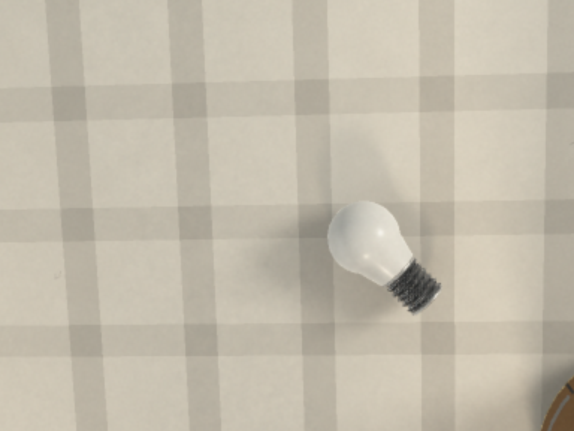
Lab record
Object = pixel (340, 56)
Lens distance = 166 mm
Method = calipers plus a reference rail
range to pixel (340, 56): 166 mm.
